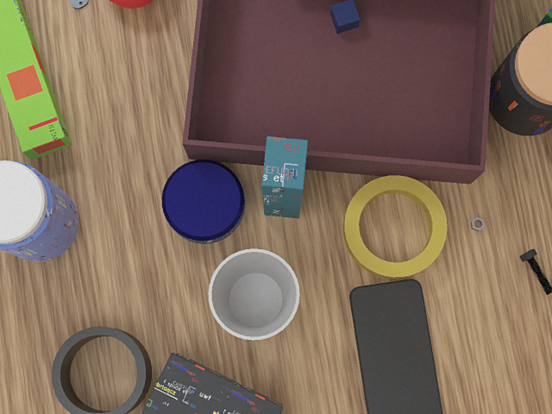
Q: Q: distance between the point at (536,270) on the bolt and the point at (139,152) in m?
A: 0.435 m
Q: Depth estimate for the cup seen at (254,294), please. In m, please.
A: 1.035 m
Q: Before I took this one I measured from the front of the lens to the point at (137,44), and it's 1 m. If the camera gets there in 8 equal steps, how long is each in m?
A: 0.125 m
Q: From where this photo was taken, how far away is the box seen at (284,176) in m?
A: 0.81 m
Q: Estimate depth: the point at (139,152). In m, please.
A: 0.983 m
